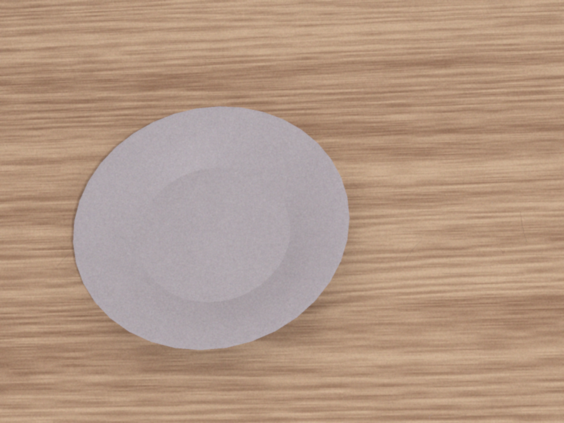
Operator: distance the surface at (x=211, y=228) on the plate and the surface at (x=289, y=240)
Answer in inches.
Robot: Taking depth into account, the surface at (x=211, y=228) on the plate and the surface at (x=289, y=240) are 2 inches apart.
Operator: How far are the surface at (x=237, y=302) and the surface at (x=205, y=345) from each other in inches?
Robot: From the surface at (x=237, y=302) to the surface at (x=205, y=345) it is 1.5 inches.
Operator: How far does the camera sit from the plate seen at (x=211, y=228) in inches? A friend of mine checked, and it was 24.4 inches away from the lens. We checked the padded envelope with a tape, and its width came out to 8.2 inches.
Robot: The camera sees the plate seen at (x=211, y=228) at a depth of 24.4 inches.
